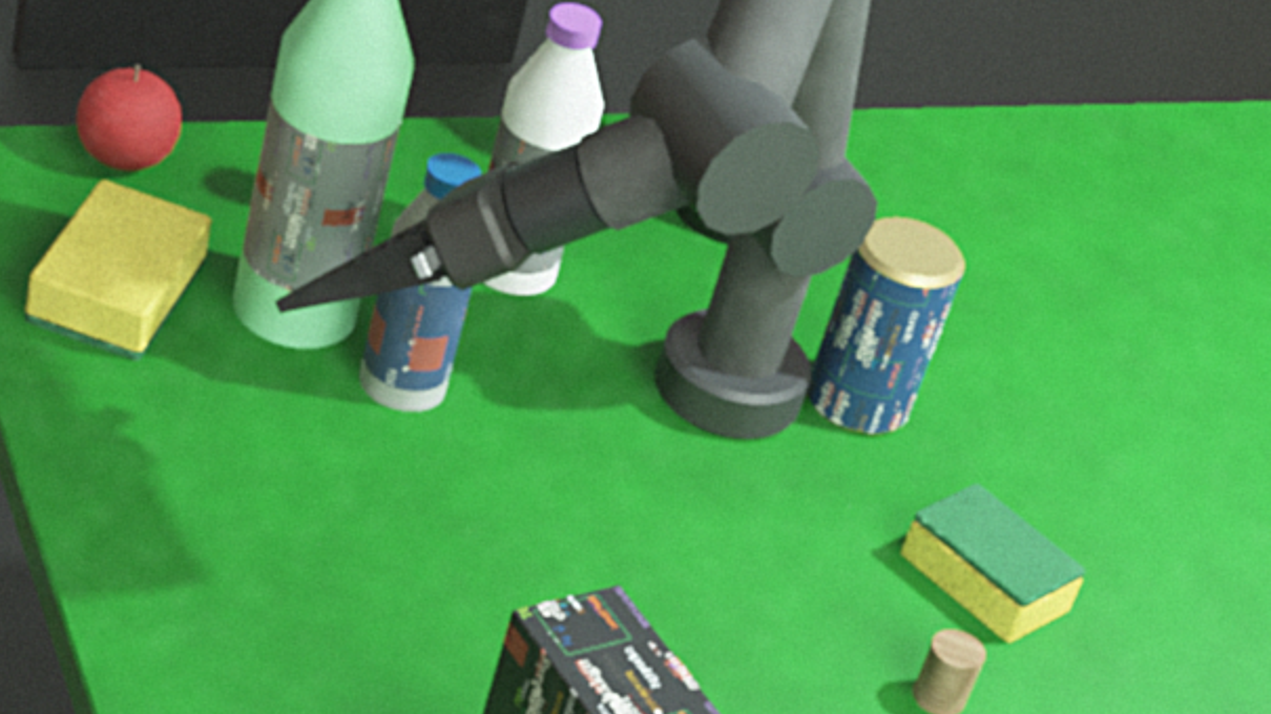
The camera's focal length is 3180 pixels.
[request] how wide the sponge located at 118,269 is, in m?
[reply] 0.08 m
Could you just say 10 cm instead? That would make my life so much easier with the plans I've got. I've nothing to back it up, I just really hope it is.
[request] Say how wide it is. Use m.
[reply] 0.08 m
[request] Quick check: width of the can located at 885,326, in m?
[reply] 0.06 m
